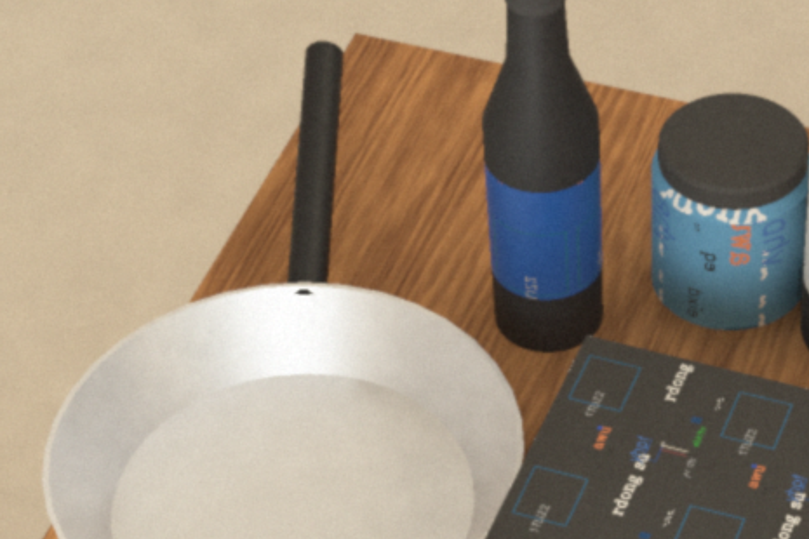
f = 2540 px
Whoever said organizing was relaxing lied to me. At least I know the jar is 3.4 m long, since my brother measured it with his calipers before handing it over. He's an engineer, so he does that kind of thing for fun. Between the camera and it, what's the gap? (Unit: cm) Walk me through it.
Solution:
3.4 m can't be right, so I'll go by the picture.
Actual span: about 12.6 cm
Endpoints: (730, 93), (730, 329)
Span in pixels = 329 - 93 = 236 px
Distance = focal length * actual span / span in pixels = 2540 * 12.6 / 236 = 135.6 cm
